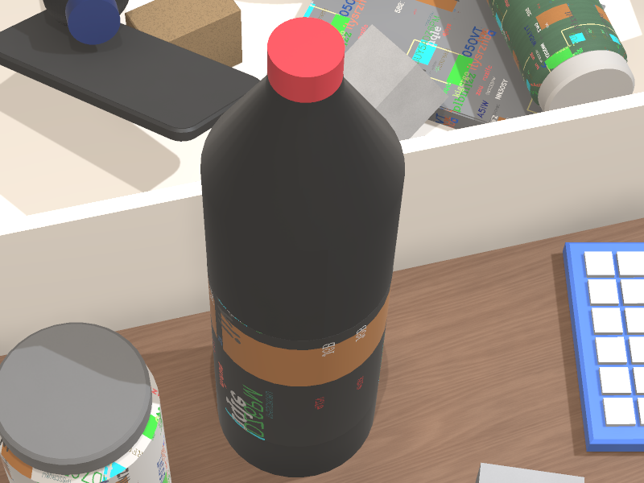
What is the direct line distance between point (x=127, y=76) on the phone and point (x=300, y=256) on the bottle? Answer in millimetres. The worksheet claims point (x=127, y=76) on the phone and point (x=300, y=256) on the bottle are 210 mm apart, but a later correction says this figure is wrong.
273 mm.
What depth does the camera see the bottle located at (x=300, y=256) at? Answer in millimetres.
633 mm.
